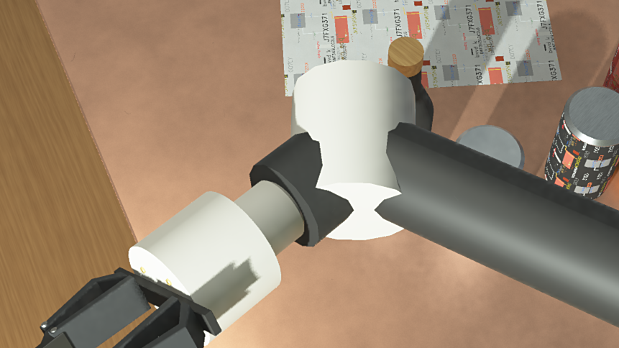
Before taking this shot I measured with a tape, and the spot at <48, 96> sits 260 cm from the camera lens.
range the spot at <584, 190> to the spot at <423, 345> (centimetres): 28.2
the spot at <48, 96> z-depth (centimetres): 260
